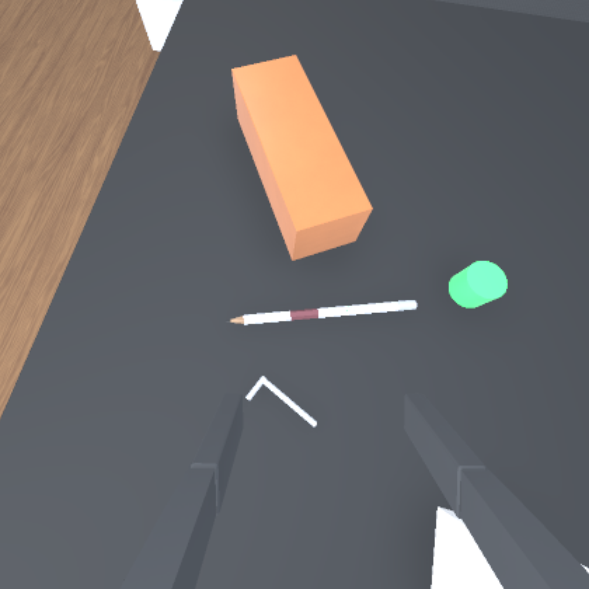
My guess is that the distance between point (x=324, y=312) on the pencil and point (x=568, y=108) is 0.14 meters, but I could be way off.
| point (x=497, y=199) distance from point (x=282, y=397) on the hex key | 0.246 meters |
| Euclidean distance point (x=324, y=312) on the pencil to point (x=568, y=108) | 0.328 meters |
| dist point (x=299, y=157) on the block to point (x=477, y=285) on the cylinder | 0.154 meters |
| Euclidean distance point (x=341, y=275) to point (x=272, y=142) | 0.112 meters |
